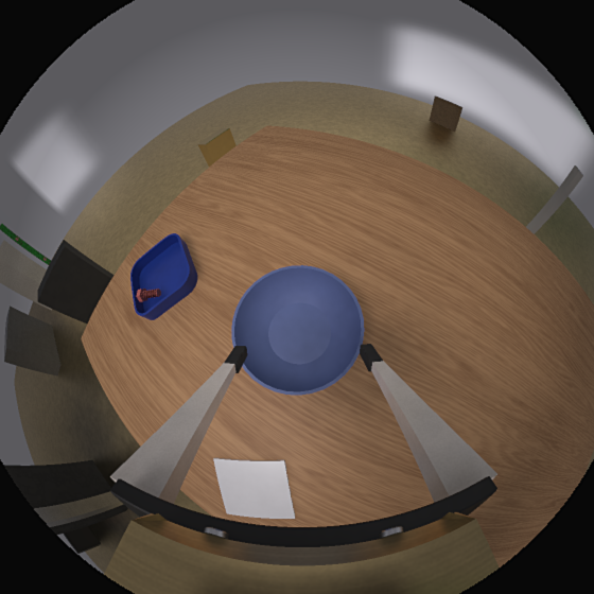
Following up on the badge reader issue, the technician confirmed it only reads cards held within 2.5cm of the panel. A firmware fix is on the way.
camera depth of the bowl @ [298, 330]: 22cm.
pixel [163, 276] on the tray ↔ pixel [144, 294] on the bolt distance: 4cm.
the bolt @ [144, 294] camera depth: 25cm.
